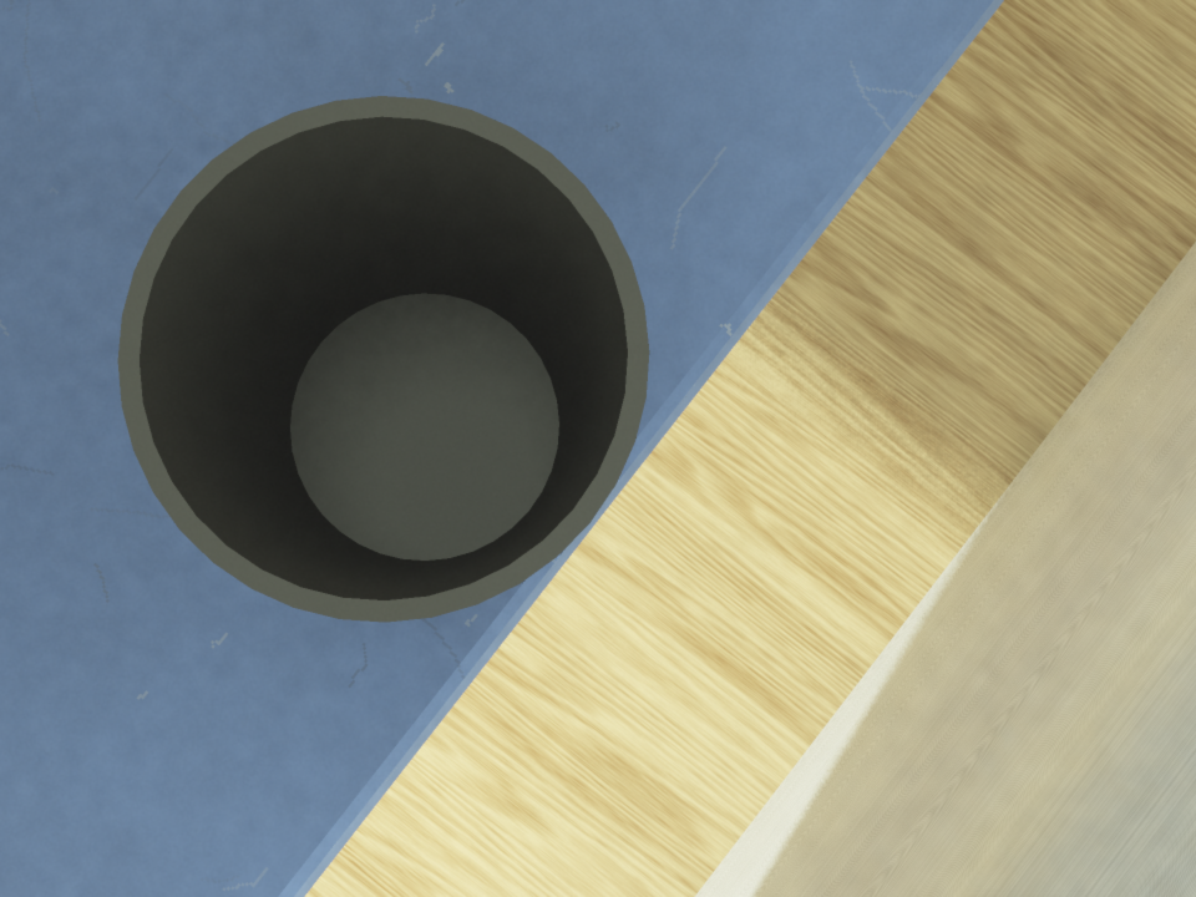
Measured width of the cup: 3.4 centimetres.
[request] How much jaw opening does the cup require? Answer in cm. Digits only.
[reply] 3.4
